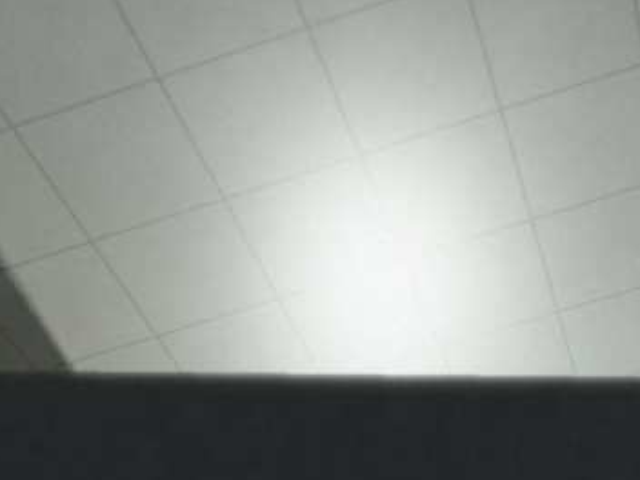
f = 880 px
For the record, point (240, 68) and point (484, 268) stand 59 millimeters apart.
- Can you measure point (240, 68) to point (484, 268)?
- 59 millimeters
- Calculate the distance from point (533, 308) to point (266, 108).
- Straight line: 67 millimeters.
